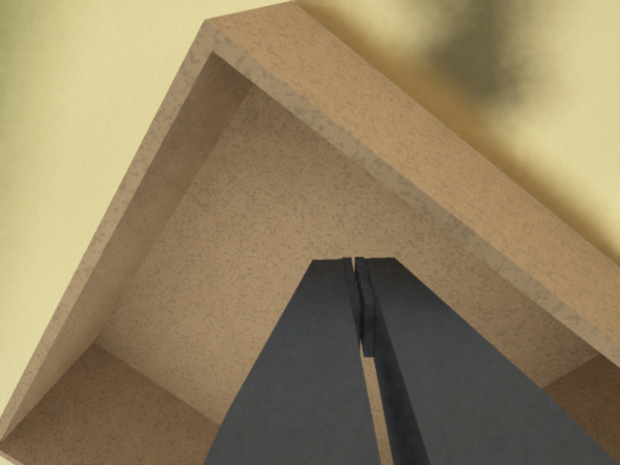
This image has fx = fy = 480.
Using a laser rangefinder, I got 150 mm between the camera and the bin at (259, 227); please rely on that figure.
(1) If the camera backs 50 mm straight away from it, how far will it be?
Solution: 200 mm
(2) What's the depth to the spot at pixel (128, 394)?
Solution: 187 mm
